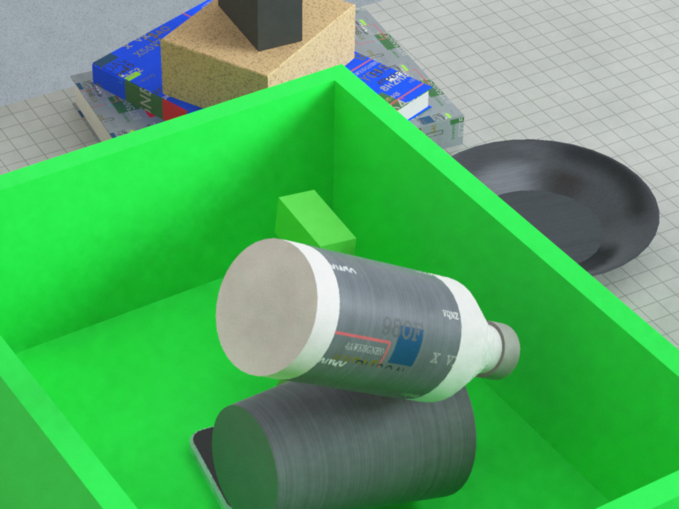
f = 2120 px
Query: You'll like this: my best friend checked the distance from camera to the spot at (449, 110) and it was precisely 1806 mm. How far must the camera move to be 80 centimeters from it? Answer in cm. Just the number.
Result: 100.6
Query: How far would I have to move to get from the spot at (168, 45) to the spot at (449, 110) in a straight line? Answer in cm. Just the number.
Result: 24.7
